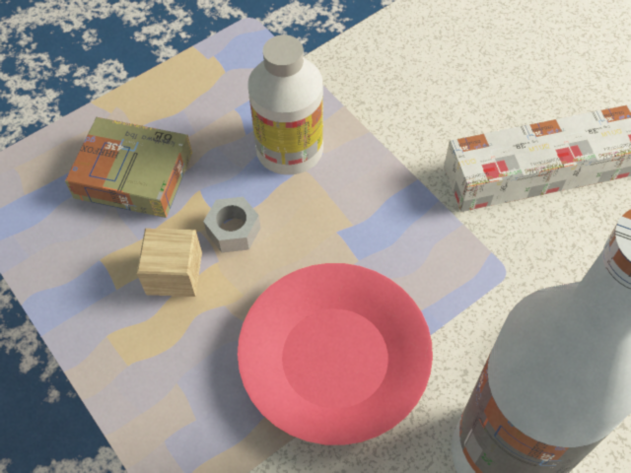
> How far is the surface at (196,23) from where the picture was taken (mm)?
1936 mm
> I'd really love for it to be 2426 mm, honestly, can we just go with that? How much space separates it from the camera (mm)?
1936 mm
